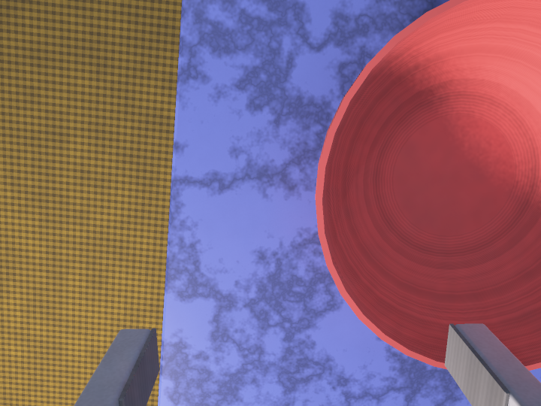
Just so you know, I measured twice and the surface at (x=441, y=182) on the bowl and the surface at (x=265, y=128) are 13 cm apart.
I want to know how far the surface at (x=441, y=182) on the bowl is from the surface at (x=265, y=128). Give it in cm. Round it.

13 cm

